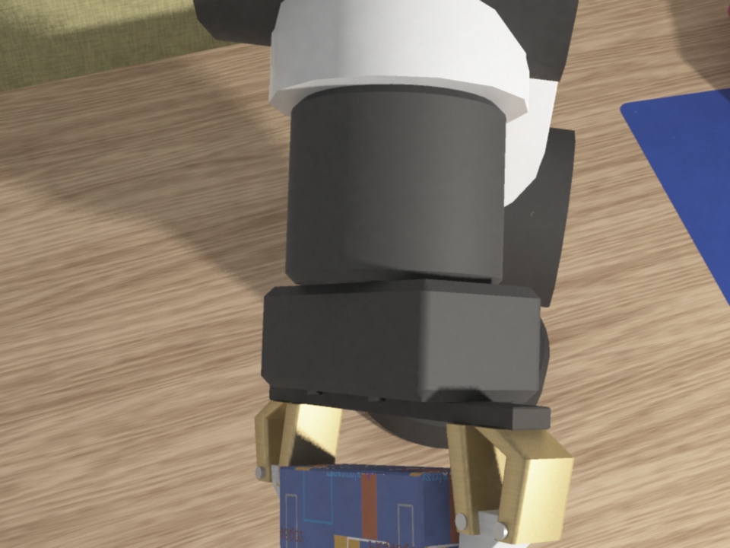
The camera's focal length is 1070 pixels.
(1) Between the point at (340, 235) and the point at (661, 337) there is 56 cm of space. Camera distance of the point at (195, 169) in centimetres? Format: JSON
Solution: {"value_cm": 94}
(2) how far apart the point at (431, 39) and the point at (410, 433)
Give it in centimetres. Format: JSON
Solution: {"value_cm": 47}
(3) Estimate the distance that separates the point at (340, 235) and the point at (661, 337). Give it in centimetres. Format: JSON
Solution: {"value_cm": 56}
